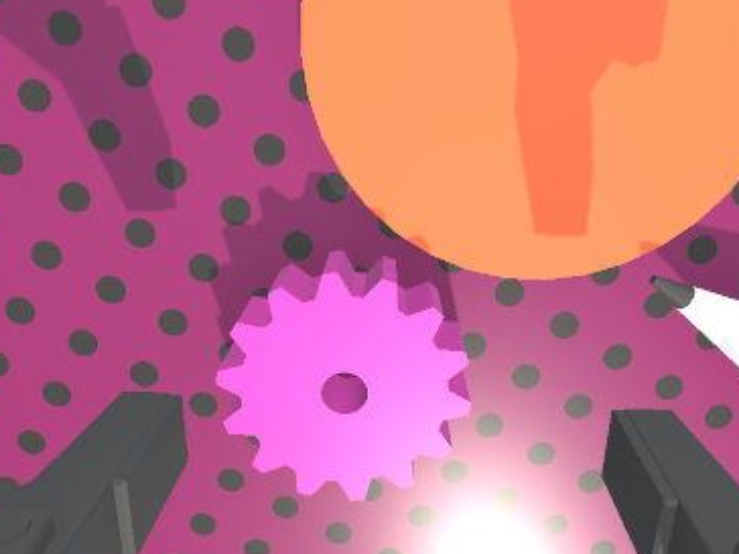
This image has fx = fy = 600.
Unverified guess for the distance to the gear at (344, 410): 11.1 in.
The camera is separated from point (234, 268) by 4.7 in.
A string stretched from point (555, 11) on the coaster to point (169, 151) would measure 2.9 in.
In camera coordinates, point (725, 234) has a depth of 4.5 in.
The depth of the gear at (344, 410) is 4.5 in.
